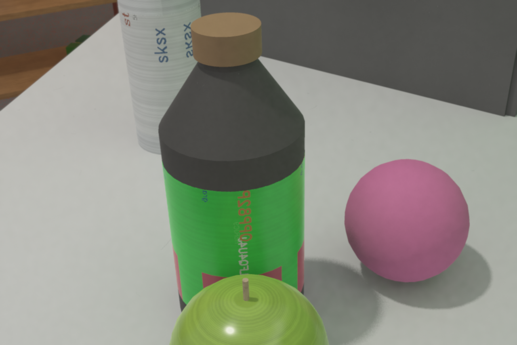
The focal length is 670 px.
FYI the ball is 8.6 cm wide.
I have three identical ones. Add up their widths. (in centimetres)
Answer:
25.8 cm
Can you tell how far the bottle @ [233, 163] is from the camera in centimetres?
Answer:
38 cm
